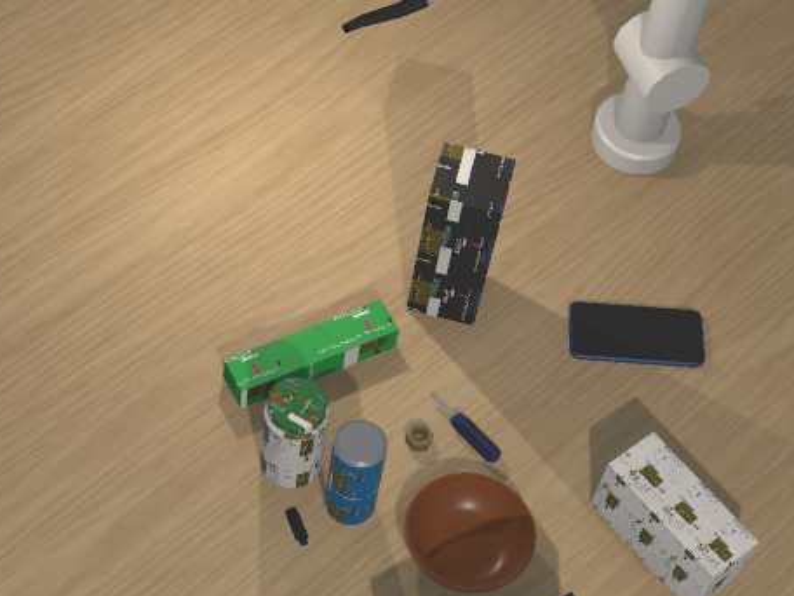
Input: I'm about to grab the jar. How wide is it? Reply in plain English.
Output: The jar has a width of 0.06 meters.
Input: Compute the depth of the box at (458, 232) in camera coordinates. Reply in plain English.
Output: The camera is separated from the box at (458, 232) by 1.82 meters.
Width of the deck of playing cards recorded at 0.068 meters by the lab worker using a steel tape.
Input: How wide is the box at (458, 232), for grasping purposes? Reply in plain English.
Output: Edge to edge, the box at (458, 232) spans 0.08 meters.
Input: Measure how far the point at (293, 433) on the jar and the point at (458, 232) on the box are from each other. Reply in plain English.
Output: A straight line from the point at (293, 433) on the jar to the point at (458, 232) on the box would be 0.28 meters long.
